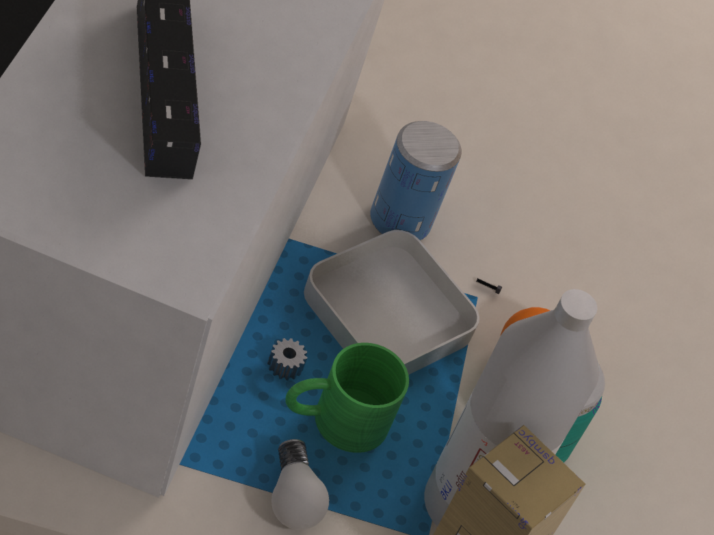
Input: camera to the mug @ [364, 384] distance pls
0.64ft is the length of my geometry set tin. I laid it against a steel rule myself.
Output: 5.3ft
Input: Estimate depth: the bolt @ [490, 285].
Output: 5.7ft
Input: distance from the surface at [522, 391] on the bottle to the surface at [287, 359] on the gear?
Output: 1ft
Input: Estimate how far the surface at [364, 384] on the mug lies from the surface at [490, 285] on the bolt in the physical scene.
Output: 0.7ft
